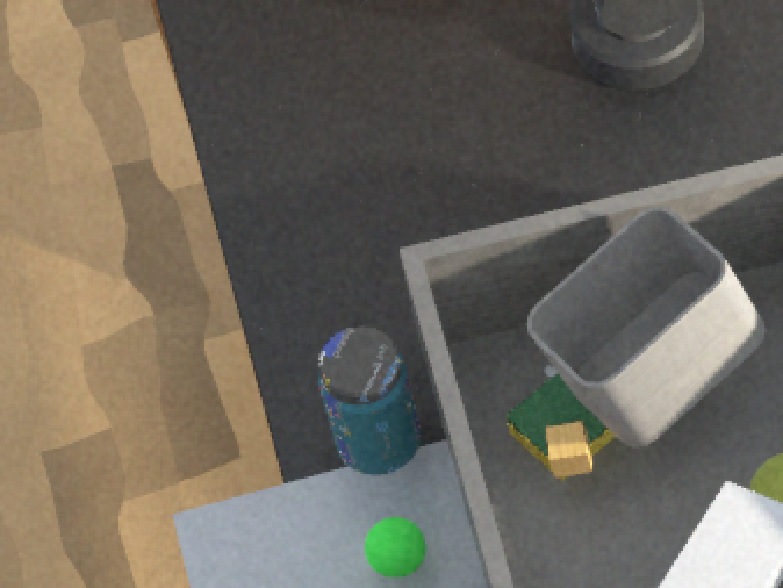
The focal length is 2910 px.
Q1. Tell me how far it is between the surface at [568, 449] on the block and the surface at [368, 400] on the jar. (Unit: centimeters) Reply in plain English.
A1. It's about 14 centimetres.

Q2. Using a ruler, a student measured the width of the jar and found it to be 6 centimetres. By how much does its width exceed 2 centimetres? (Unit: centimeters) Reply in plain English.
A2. That comes to 4 centimetres.

